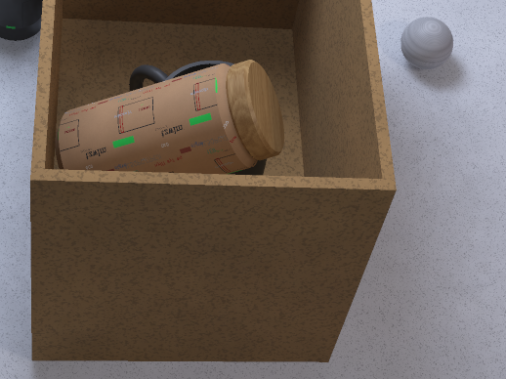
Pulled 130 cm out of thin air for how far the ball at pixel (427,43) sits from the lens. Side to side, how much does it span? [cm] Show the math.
Depth ~ 105.0 cm
Edges: (400, 42), (452, 42)
Span in pixels = 452 - 400 = 52 px
Focal length ~ 1310 px
Real span = depth * span in pixels / focal length = 105.0 * 52 / 1310 = 4.2 cm
